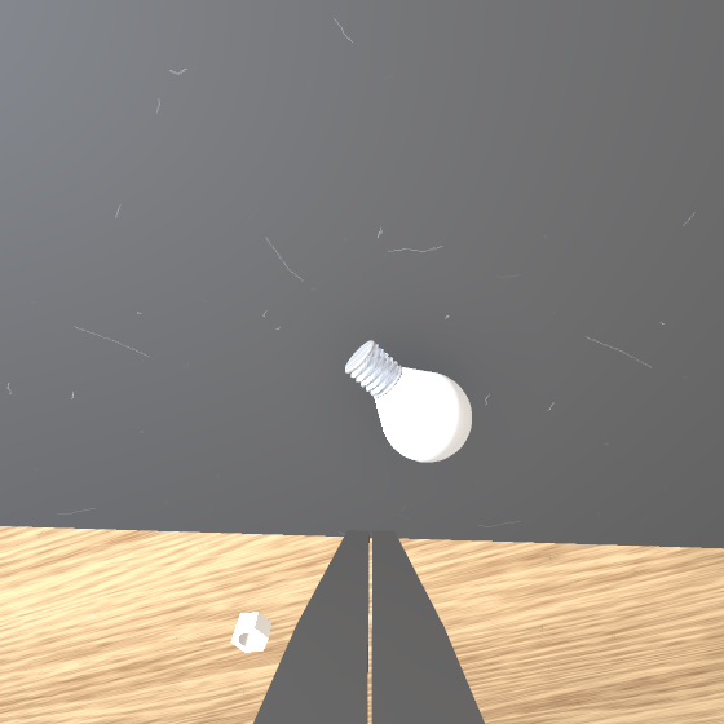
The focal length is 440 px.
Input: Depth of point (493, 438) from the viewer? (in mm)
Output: 208 millimeters
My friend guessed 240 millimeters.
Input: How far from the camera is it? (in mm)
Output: 208 millimeters
